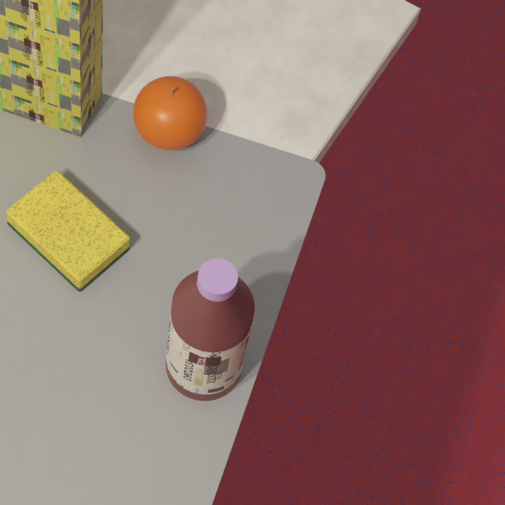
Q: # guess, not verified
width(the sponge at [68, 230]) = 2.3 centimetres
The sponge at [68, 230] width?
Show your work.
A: Distance from the camera: about 135.3 cm
Edges: (42, 256), (92, 203)
Span in pixels = sqrt((92 - 42)^2 + (256 - 203)^2) = 73 px
Focal length: about 1560 px
Physical span = distance from the camera * span in pixels / focal length = 135.3 * 73 / 1560 = 6.3 cm
